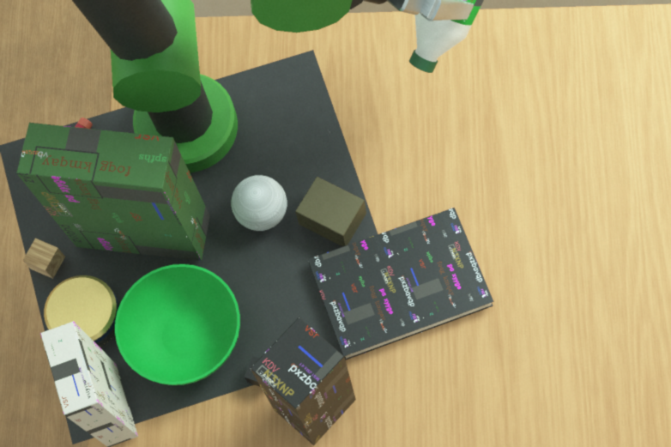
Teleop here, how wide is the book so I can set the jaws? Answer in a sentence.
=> It measures about 0.13m.
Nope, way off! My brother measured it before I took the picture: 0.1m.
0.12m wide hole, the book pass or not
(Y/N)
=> Y
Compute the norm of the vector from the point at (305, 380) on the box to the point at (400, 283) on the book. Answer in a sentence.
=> I get 0.2m.
